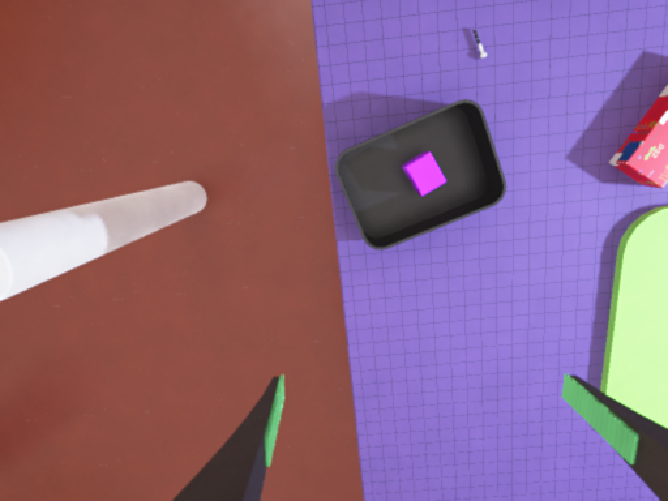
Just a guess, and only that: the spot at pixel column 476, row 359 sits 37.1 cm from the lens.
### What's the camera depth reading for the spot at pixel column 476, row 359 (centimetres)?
51.4 cm.

